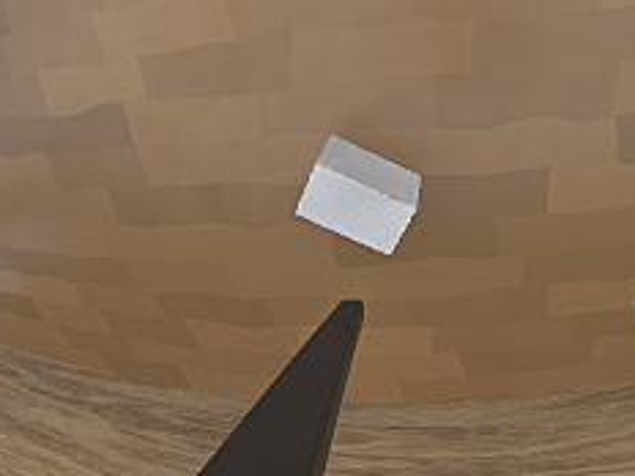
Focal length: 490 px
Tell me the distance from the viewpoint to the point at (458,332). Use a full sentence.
The distance between the lens and the point at (458,332) is 281 mm.

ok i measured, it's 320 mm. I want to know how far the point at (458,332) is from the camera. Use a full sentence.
The distance from the camera to the point at (458,332) is 320 mm.

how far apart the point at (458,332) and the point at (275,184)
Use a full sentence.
A string stretched from the point at (458,332) to the point at (275,184) would measure 154 mm.

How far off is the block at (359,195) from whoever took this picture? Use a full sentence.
The block at (359,195) is at a depth of 234 mm.

